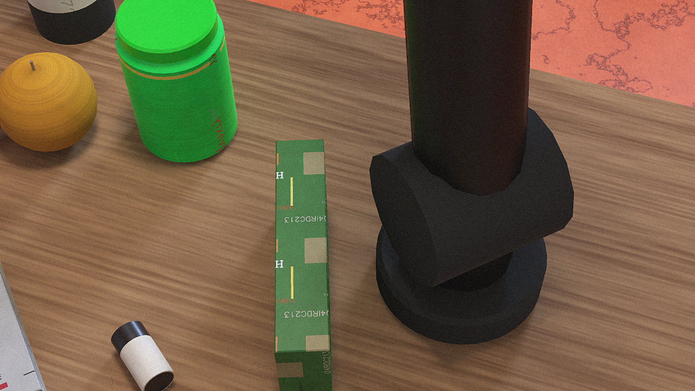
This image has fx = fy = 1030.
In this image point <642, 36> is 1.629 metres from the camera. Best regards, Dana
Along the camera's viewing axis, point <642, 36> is 1.629 metres out.
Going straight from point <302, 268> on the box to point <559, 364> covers 0.18 metres.
